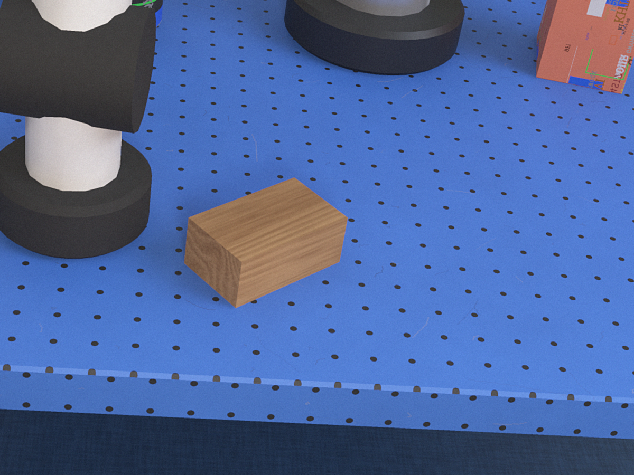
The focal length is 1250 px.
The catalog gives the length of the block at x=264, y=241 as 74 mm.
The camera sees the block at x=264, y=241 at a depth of 571 mm.
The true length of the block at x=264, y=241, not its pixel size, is 74 mm.
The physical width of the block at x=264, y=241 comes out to 47 mm.
